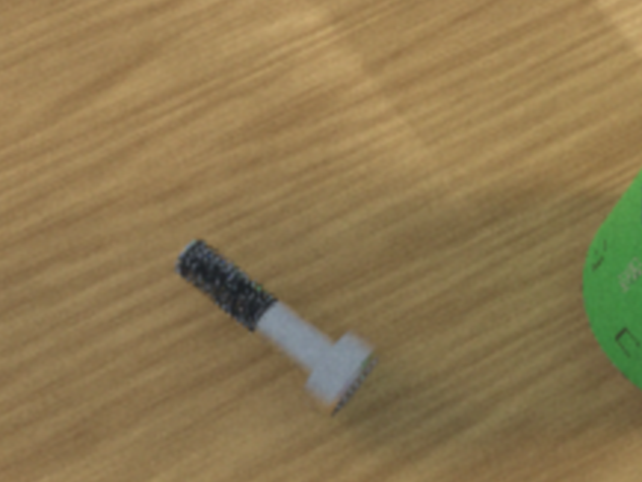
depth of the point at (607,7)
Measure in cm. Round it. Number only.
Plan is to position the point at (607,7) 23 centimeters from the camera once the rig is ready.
26
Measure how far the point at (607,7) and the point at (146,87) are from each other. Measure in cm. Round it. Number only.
11
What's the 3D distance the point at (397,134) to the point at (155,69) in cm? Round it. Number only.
6
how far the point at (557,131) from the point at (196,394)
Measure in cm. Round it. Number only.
10
